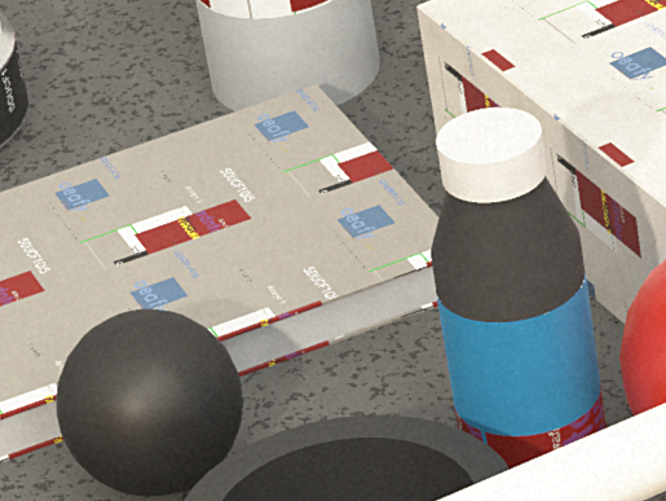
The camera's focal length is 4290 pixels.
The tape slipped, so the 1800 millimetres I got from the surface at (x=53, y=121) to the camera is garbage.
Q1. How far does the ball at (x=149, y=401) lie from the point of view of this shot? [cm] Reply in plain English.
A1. The distance from the camera to the ball at (x=149, y=401) is 127 centimetres.

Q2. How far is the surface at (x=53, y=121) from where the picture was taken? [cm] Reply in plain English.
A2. In camera coordinates, the surface at (x=53, y=121) has a depth of 151 centimetres.

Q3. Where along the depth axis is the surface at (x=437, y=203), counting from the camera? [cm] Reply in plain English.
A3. Along the camera's viewing axis, the surface at (x=437, y=203) is 142 centimetres out.

